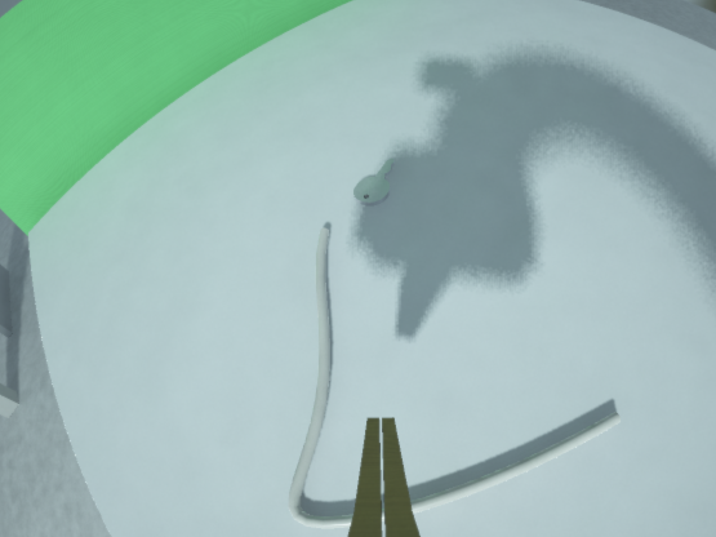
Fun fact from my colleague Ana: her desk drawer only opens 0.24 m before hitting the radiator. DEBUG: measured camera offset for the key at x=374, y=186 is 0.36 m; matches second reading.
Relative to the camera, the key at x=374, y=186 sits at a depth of 0.36 m.
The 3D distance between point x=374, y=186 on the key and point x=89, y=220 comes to 0.44 m.
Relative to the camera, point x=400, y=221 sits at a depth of 0.33 m.
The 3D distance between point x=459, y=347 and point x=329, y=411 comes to 0.1 m.
